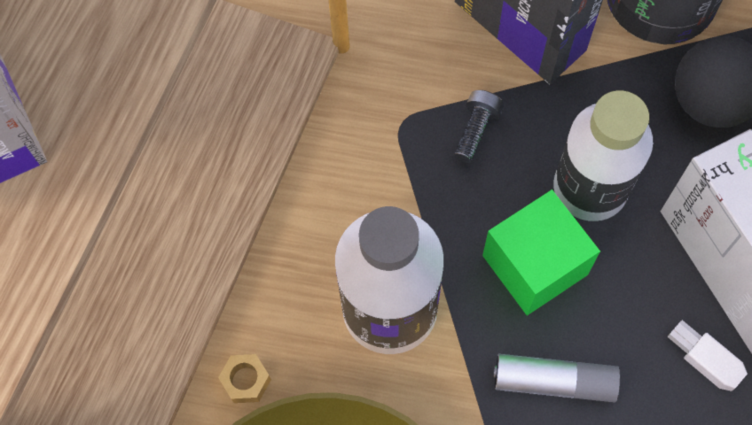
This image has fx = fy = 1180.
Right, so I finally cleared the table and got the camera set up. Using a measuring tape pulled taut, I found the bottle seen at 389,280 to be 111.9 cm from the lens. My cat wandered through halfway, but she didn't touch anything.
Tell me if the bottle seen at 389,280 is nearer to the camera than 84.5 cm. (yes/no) No
